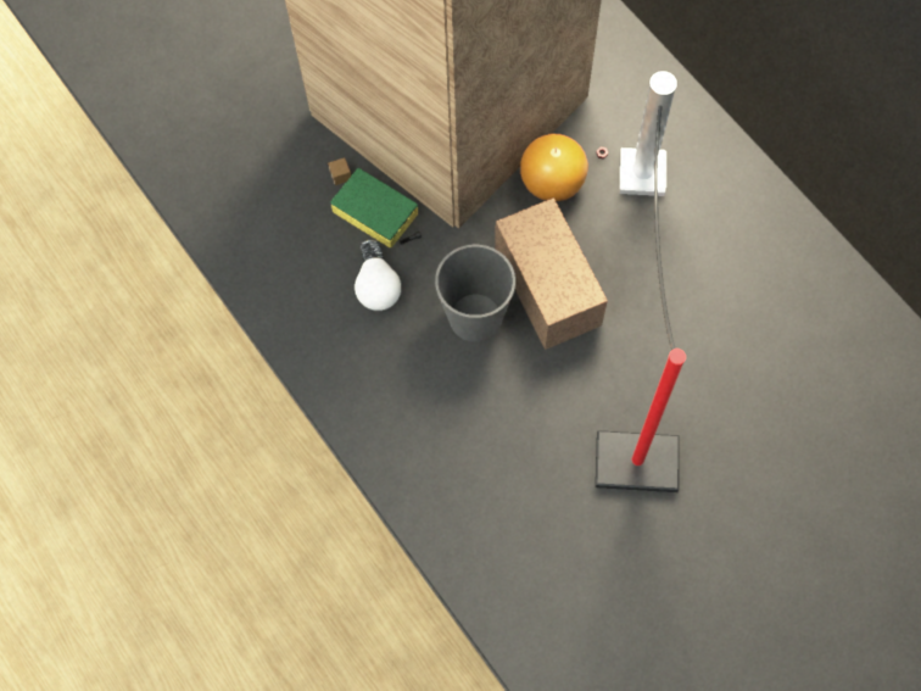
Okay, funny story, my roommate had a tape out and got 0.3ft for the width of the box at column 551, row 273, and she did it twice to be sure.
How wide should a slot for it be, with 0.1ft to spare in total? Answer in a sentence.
Going by the figure you gave, it's 0.4ft.
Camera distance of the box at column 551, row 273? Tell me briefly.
5.1ft from the camera.
